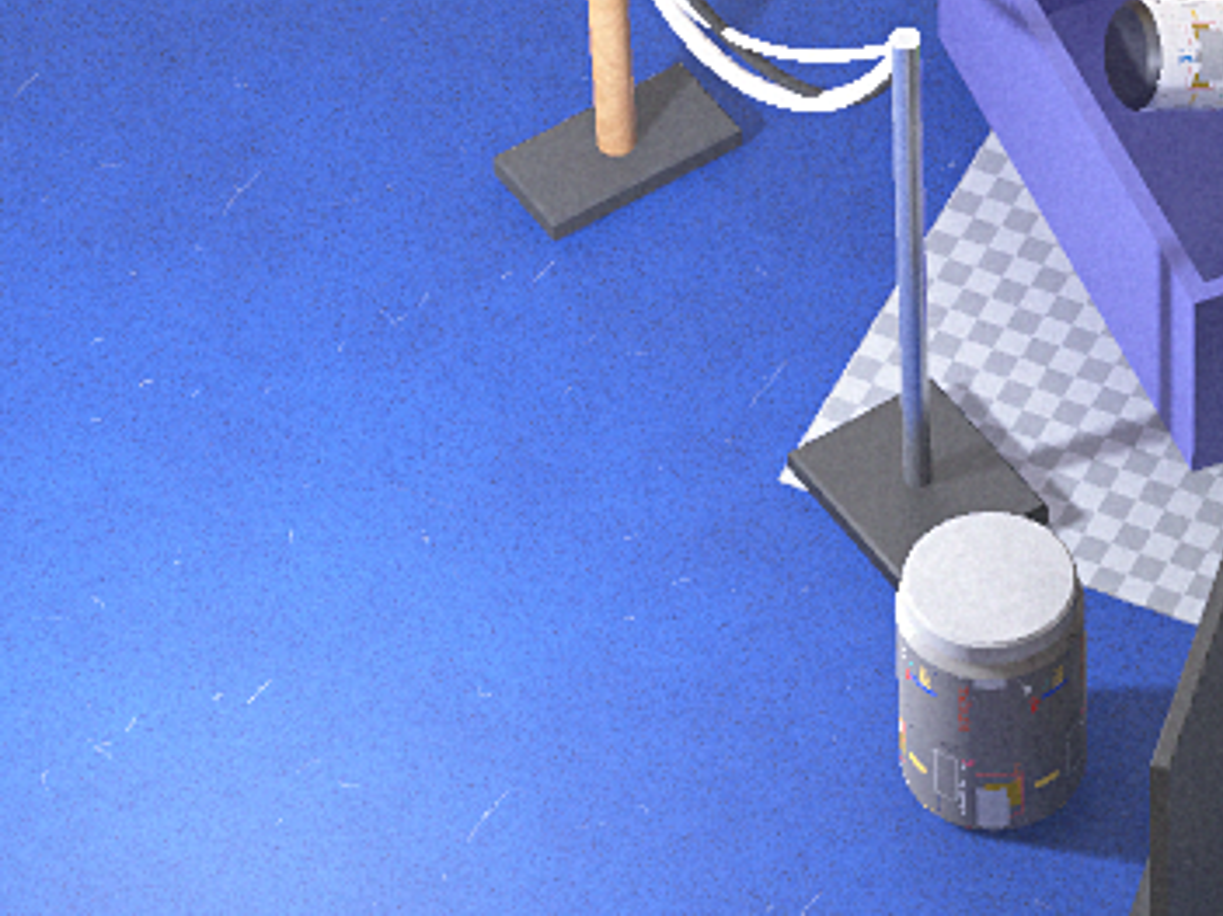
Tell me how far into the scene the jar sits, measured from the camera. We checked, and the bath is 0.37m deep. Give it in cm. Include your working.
Physical span ~ 14.8 cm
Endpoints: (991, 513), (991, 827)
Span in the image = 827 - 513 = 314 px
Focal length ~ 9340 px
Depth = focal length * physical span / span in the image = 9340 * 14.8 / 314 = 440.2 cm
